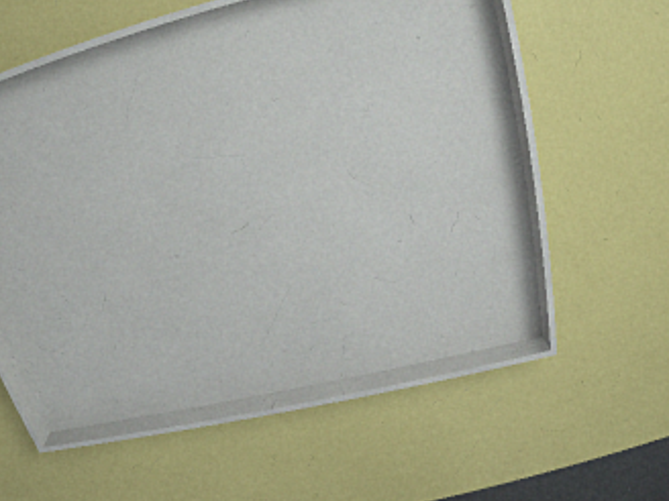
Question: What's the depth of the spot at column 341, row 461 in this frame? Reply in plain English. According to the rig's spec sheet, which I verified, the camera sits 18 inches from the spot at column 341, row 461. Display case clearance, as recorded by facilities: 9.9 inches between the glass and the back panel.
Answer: The depth at the spot at column 341, row 461 is 18 inches.

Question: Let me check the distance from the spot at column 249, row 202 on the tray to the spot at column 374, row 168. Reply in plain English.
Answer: As the crow flies, the spot at column 249, row 202 on the tray to the spot at column 374, row 168 is 2.8 inches.

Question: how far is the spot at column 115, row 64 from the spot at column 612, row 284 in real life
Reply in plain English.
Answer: A straight line from the spot at column 612, row 284 to the spot at column 115, row 64 would be 12.6 inches long.

